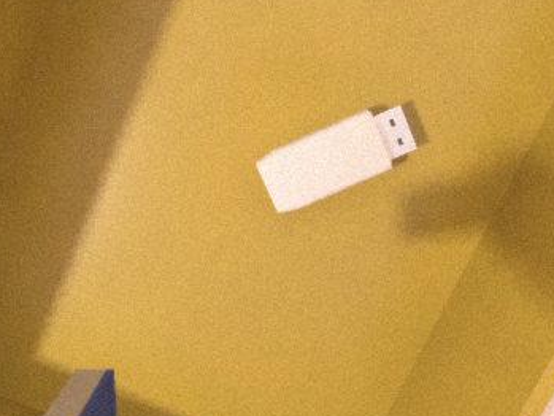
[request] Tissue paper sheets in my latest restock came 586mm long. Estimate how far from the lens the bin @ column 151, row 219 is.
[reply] 203mm
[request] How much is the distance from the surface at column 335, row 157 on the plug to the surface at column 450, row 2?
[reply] 58mm
